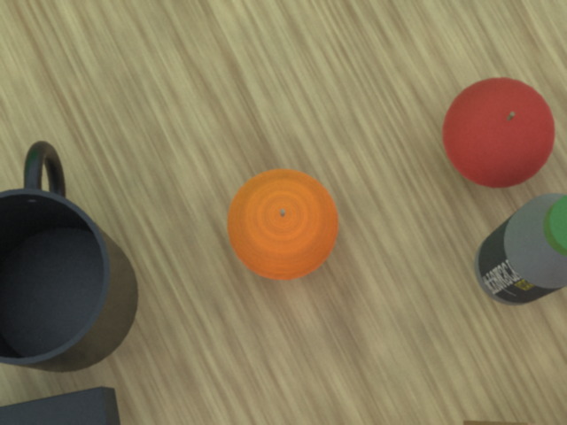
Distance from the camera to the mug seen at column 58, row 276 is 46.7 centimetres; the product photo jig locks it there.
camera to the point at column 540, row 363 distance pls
46.2 centimetres
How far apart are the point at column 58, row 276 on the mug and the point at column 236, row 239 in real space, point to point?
8.7 centimetres
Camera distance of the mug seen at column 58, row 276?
46.7 centimetres
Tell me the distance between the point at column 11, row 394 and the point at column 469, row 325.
20.4 centimetres
